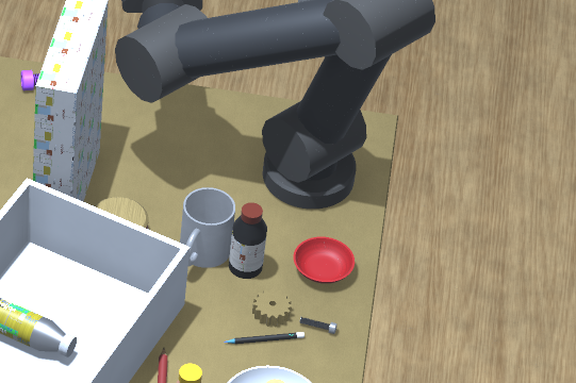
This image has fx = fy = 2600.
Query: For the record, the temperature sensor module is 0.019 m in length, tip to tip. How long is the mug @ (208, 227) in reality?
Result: About 0.11 m.
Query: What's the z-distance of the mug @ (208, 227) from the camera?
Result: About 3.68 m.
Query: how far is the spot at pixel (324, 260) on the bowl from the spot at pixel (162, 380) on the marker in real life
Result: About 0.34 m.
